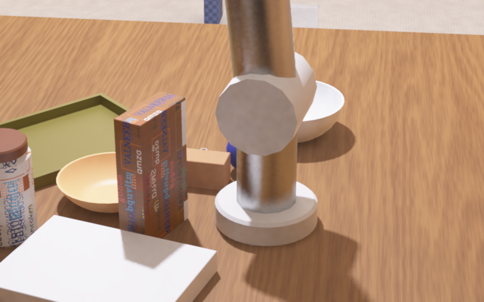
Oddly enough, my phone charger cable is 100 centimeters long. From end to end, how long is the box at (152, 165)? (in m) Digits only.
0.18
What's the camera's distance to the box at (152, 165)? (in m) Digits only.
1.4
